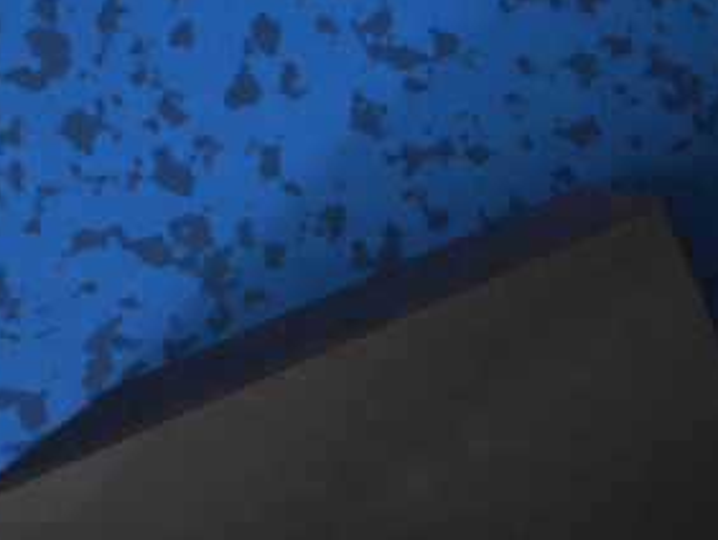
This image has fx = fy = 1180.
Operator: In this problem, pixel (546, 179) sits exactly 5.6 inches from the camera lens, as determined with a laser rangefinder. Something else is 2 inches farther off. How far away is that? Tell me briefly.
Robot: That would be 7.6 inches.
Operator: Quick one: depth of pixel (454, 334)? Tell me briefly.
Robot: The depth of pixel (454, 334) is 3.8 inches.
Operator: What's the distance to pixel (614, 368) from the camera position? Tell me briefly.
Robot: The distance between the lens and pixel (614, 368) is 3.8 inches.
